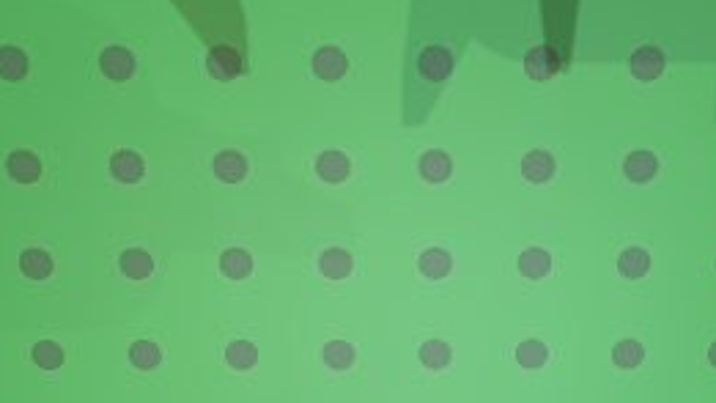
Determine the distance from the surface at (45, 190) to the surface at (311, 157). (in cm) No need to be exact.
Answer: Roughly 7 cm
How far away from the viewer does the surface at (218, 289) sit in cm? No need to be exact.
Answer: Roughly 28 cm
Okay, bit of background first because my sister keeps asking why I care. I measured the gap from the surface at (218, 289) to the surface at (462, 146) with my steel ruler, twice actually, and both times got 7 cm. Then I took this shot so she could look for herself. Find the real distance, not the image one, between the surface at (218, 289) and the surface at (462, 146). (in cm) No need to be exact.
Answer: 7 cm
